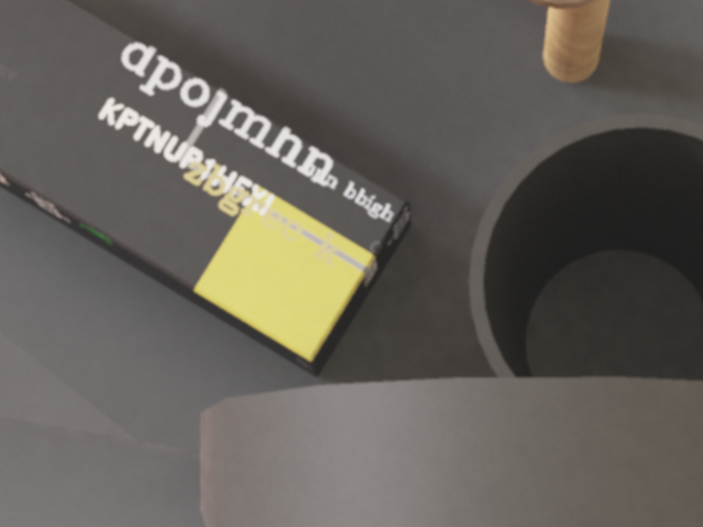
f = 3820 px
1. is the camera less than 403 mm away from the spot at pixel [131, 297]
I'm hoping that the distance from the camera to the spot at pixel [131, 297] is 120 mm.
no
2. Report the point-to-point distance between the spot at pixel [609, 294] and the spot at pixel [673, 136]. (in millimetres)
108 mm
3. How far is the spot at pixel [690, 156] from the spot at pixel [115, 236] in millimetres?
144 mm
